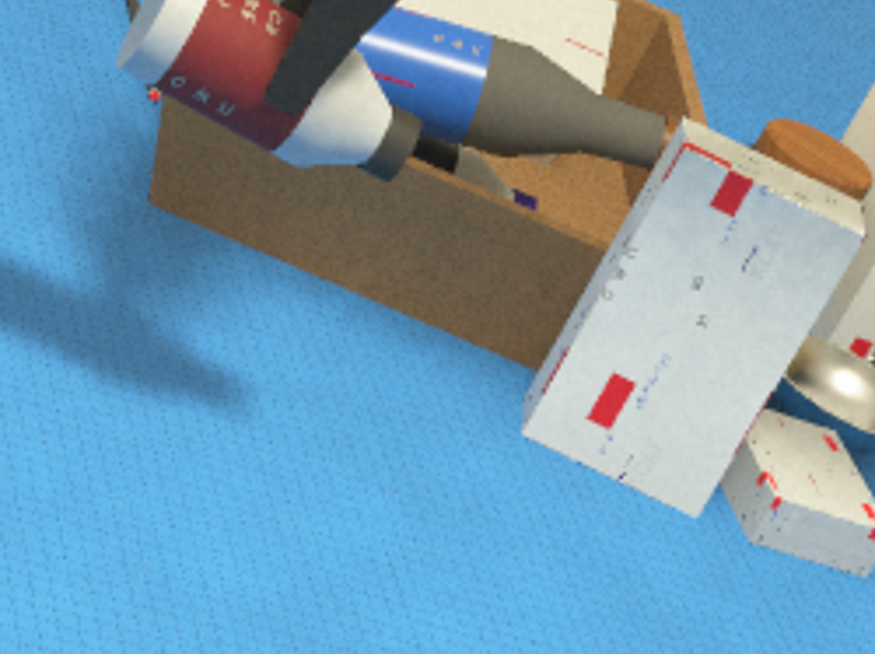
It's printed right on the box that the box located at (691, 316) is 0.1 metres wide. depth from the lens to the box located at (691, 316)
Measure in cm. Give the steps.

Actual size ~ 10.0 cm (as stated)
Opposite edges: (598, 266), (781, 370)
Size in the image = sqrt((781 - 598)**2 + (370 - 266)**2) = 210 px
Focal length ~ 3130 px
Distance from the camera = focal length * actual size / size in the image = 3130 * 10.0 / 210 = 149.0 cm
